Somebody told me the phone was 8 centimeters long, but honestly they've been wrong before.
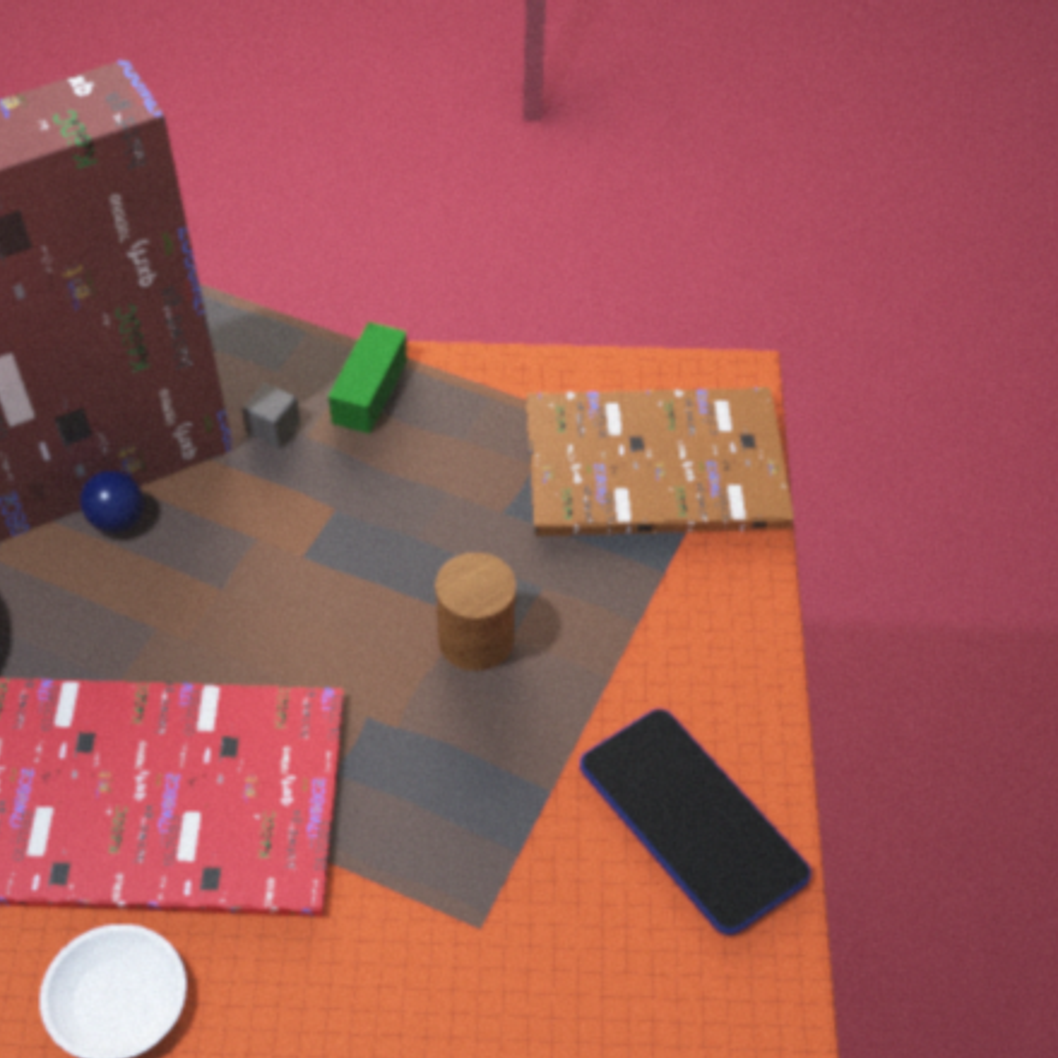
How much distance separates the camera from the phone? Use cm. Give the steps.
Real span ≈ 14.6 cm
Edges: (620, 731), (771, 908)
Apparent span = √((771 - 620)² + (908 - 731)²) = 233 px
Focal length ≈ 1540 px
Distance = focal length · real span / apparent span = 1540 · 14.6 / 233 = 96.5 cm
